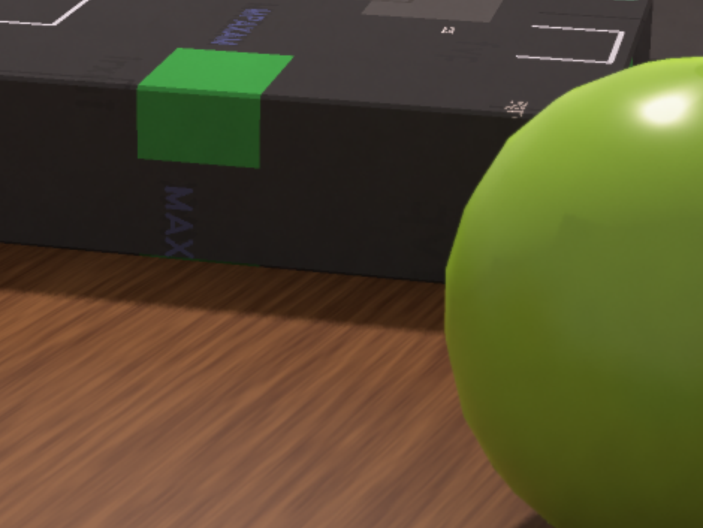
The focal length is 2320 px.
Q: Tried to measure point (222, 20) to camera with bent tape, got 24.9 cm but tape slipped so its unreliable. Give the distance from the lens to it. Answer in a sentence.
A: The camera is 50.8 cm from point (222, 20).
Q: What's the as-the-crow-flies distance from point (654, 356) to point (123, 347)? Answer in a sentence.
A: It comes to 14.2 cm.
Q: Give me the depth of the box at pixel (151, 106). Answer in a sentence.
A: It's 45.9 cm away.
